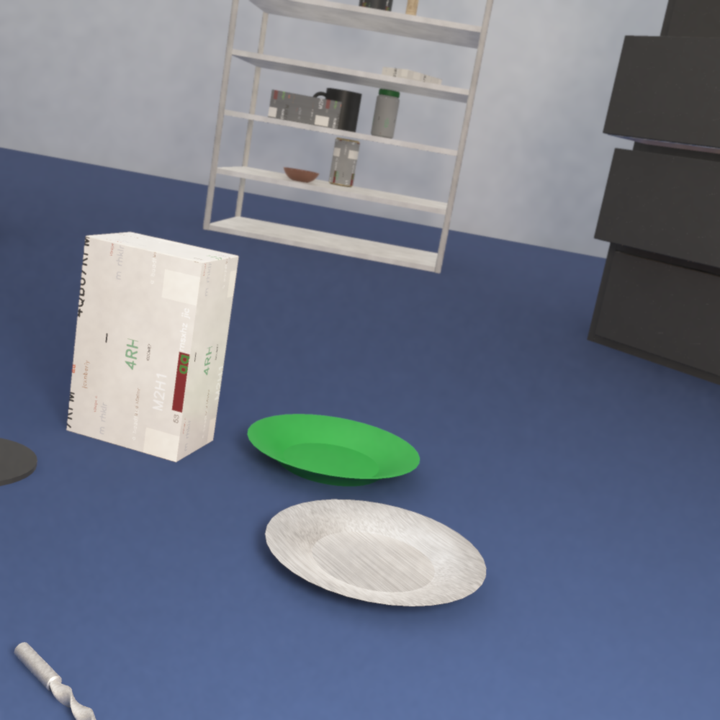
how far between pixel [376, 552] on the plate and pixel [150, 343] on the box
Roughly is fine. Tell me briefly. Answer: Around 25 centimetres, point to point.
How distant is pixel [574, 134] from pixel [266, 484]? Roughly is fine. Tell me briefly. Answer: About 296 centimetres.
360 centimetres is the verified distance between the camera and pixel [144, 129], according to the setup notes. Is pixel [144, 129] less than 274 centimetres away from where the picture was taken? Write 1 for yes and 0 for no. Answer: 0
